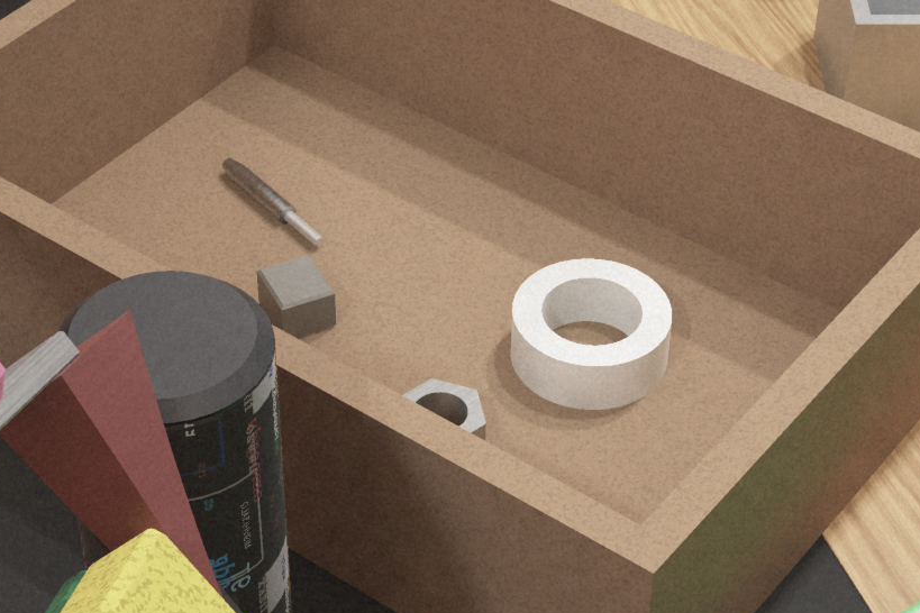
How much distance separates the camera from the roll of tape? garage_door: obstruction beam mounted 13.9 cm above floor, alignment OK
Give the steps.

Actual span: about 4.9 cm
Endpoints: (511, 330), (669, 337)
Span in the image = sqrt((669 - 511)^2 + (337 - 330)^2) = 158 px
Focal length: about 2190 px
Distance = focal length * actual span / span in the image = 2190 * 4.9 / 158 = 67.9 cm
